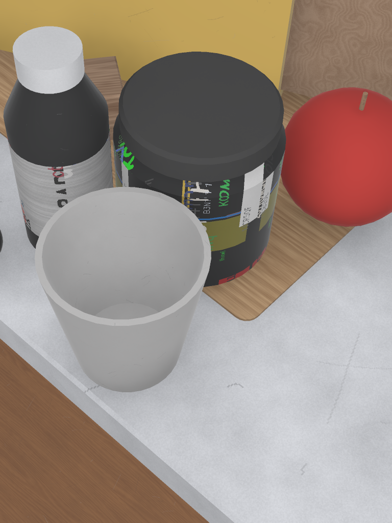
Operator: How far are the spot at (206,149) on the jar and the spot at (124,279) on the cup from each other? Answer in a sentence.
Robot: My estimate is 3.4in.
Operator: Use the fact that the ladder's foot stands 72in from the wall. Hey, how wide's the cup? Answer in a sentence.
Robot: I'd estimate 2.8in.
